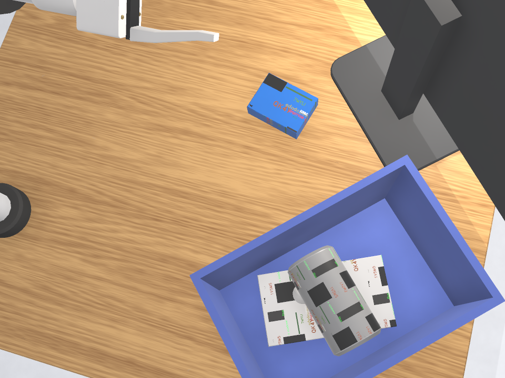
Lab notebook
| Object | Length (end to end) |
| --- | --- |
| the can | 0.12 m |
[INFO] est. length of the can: 0.12 m.
